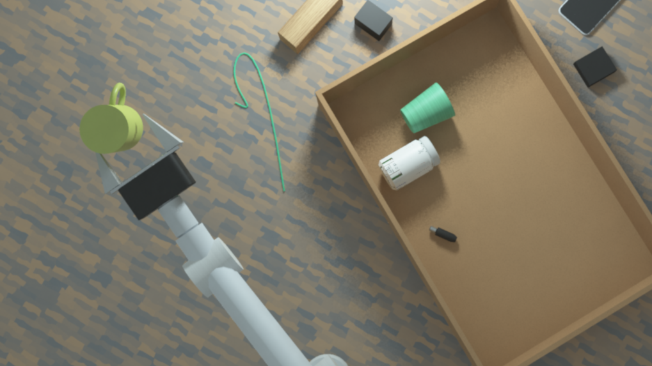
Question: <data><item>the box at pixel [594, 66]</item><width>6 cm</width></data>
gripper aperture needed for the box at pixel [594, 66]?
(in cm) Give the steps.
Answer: Actual span = 6.0 cm, as given
So the width is 6.0 cm.
